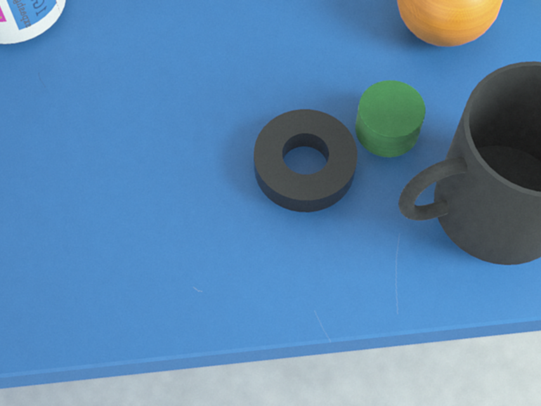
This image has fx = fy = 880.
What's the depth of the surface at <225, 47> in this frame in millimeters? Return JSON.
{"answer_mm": 658}
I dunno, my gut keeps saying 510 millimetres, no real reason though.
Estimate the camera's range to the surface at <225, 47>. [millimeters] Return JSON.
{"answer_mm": 658}
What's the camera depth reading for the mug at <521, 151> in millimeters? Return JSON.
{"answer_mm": 616}
